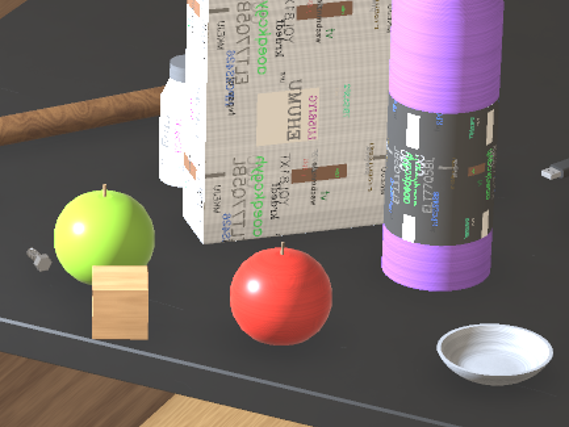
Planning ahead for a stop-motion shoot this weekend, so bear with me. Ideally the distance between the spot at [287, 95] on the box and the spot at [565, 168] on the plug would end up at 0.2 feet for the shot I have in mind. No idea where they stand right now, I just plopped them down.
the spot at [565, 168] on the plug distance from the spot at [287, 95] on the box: 1 foot
